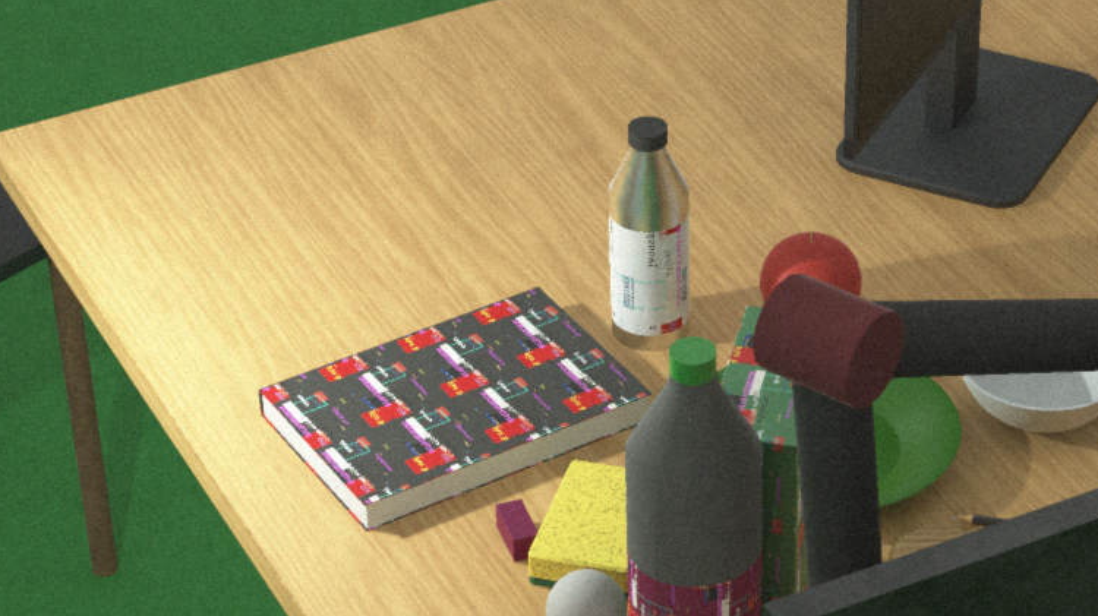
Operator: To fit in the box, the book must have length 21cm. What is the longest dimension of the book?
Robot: about 25cm
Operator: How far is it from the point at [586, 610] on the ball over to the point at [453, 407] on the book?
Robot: about 28cm
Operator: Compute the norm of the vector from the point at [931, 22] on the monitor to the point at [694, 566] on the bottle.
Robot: about 71cm
